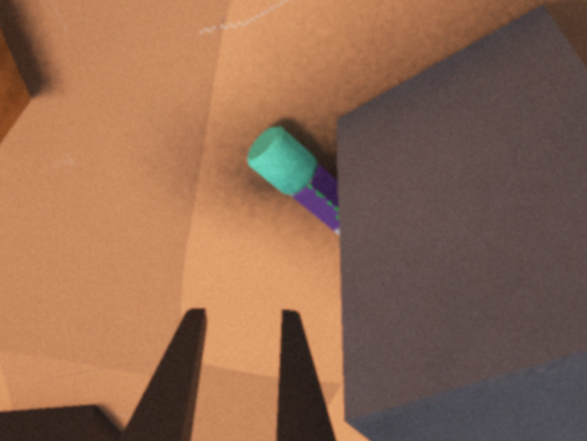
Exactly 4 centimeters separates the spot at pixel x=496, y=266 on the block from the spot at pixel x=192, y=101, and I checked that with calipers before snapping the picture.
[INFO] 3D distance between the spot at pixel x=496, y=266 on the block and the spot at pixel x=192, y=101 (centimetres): 4
